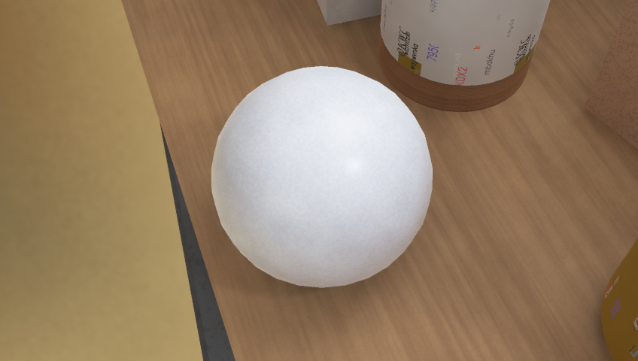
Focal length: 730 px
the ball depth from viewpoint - 7.5 inches
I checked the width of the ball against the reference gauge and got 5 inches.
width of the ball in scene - 5 inches
